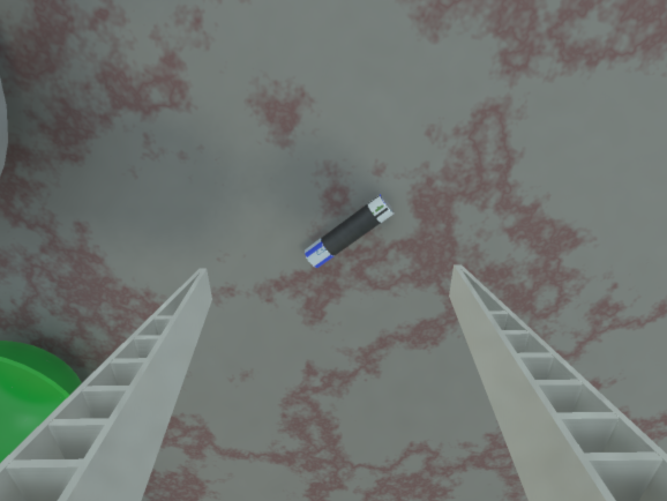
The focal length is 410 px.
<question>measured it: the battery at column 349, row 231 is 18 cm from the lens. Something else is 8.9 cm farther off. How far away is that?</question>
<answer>26.9 cm</answer>
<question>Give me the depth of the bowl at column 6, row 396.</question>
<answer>23.6 cm</answer>
